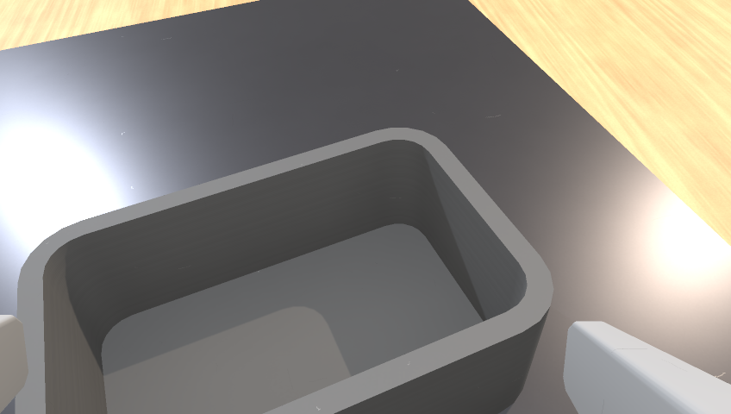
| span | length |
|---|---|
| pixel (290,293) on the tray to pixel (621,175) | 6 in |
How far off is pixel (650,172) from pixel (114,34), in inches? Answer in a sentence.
I get 13 in.
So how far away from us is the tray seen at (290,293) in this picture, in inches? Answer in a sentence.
The depth is 8 in.
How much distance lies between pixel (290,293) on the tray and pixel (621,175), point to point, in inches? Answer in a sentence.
I'll go with the given 6 in.
